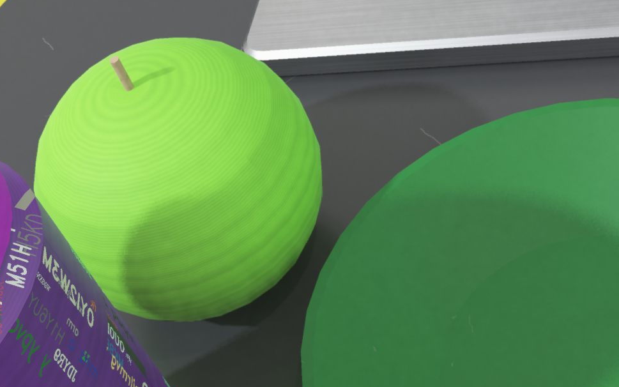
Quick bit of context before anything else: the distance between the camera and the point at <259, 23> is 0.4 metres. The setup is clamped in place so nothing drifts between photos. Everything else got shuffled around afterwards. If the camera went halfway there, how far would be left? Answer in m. 0.2 meters
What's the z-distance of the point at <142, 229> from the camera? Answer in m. 0.289 meters
